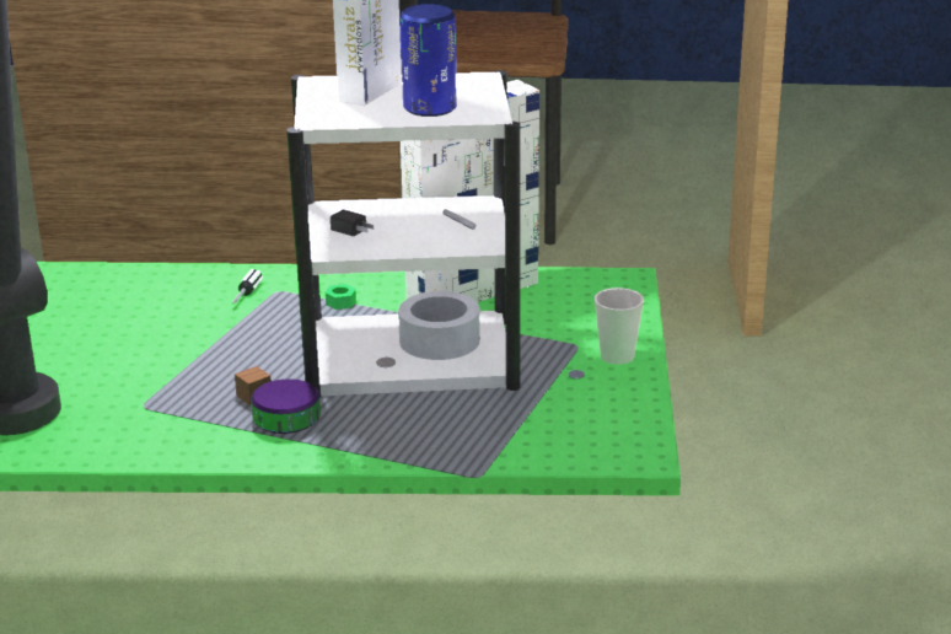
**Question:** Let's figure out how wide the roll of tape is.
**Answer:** I'd put it at 0.4 ft.

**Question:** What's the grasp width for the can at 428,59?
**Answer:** The can at 428,59: about 0.2 ft.

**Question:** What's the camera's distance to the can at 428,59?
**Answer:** It's about 6.5 ft away.

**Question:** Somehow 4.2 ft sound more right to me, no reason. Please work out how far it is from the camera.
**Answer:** That's 6.5 ft.

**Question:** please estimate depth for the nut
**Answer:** Looks like 7.8 ft.

